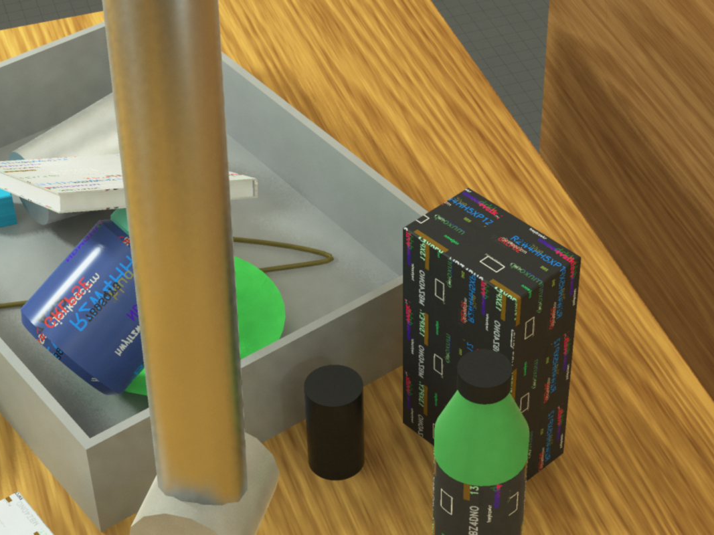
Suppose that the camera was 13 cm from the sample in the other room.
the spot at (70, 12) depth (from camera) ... 278.7 cm
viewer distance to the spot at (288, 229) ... 125.2 cm
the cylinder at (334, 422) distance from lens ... 103 cm
